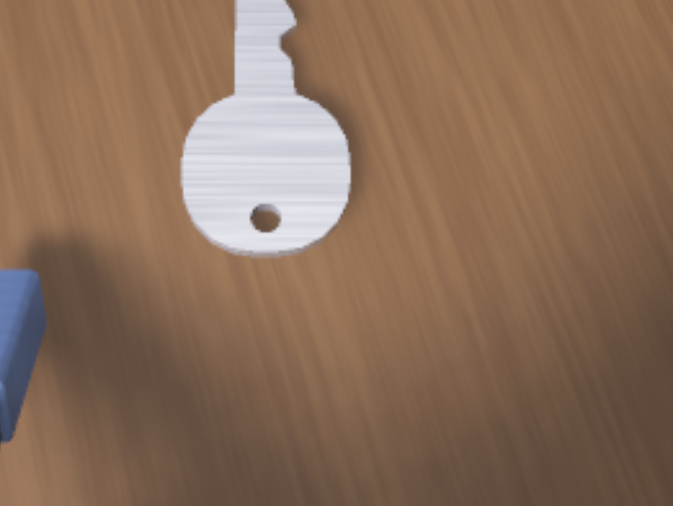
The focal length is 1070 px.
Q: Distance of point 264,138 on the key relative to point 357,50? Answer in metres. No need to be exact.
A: 0.02 metres
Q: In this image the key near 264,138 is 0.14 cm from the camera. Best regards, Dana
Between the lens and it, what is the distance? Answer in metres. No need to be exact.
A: I think there's been a mix-up: it looks like 0.14 metres, not 0.14 cm.
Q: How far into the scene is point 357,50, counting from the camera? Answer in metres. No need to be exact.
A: 0.15 metres, roughly.
